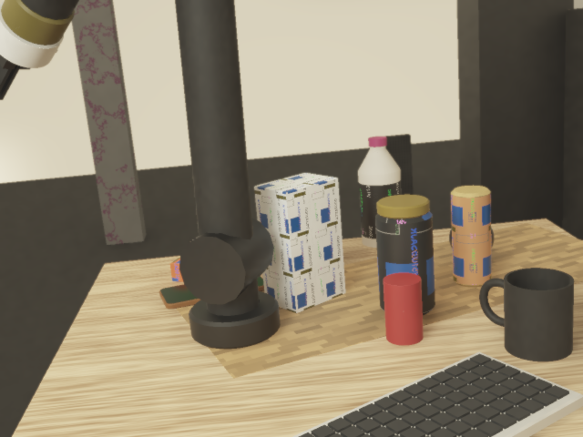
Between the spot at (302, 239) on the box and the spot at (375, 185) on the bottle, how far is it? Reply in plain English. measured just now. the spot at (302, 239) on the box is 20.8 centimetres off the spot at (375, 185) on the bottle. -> Straight line: 20.8 centimetres.
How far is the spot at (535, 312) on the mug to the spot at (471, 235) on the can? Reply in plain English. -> 17.3 centimetres
